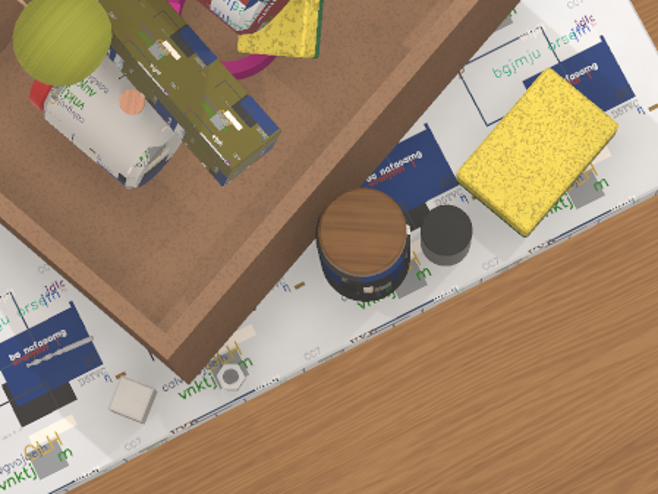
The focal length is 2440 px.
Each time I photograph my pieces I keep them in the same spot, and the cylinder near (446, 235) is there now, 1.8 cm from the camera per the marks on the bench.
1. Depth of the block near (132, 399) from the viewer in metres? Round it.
1.9 m
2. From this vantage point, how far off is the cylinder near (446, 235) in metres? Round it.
I think there's been a mix-up: it looks like 1.8 m, not 1.8 cm.
